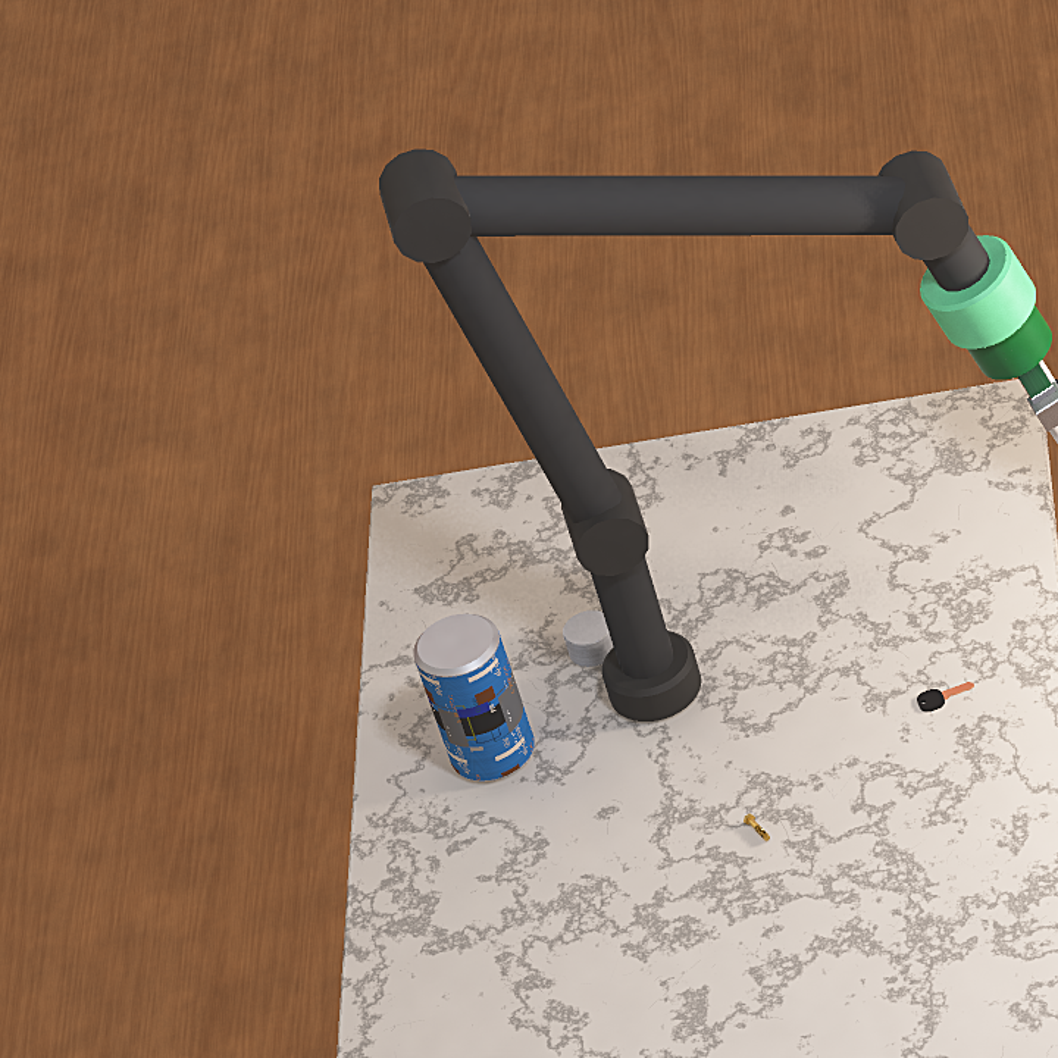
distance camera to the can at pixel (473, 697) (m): 3.39
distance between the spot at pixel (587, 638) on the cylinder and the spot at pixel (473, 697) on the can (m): 0.15
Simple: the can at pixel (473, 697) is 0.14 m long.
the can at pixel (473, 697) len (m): 0.14
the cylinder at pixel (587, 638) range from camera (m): 3.71
